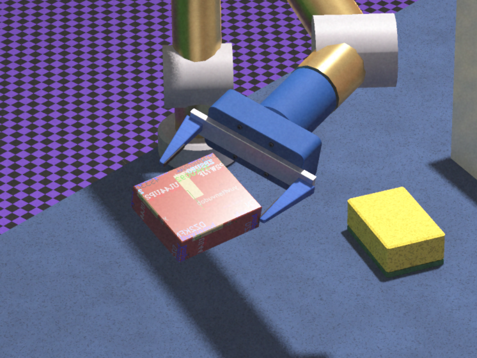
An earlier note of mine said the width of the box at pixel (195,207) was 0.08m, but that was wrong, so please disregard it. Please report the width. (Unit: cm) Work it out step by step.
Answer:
Distance from the camera ~ 207.0 cm
Endpoints: (149, 227), (242, 186)
Size in pixels = sqrt((242 - 149)**2 + (227 - 186)**2) = 102 px
Focal length ~ 2380 px
Physical size = distance from the camera * size in pixels / focal length = 207.0 * 102 / 2380 = 8.9 cm
